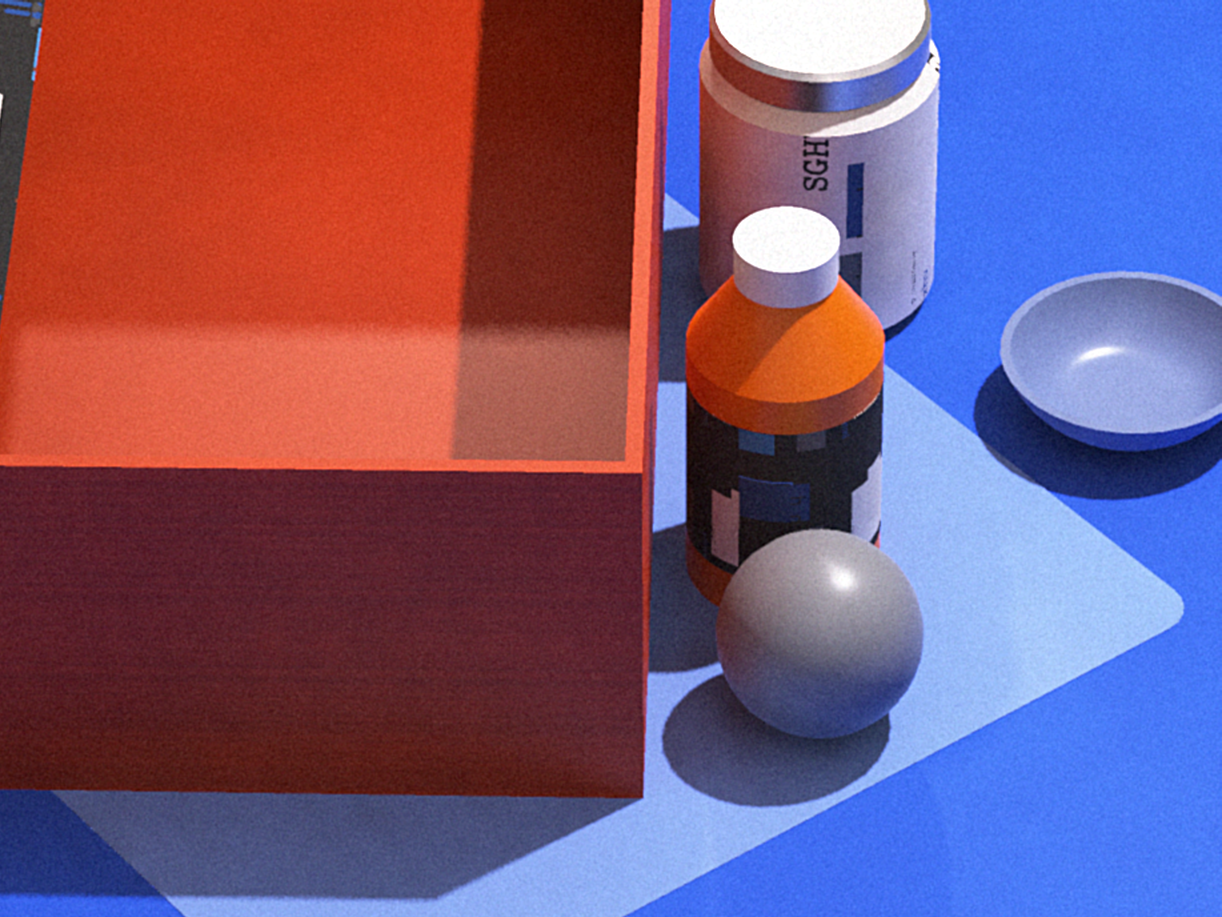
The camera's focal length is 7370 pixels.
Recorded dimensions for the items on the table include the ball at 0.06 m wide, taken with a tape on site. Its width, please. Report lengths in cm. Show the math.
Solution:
Real span = 6.0 cm (your figure)
No estimate is needed, so the answer is 6.0 cm.
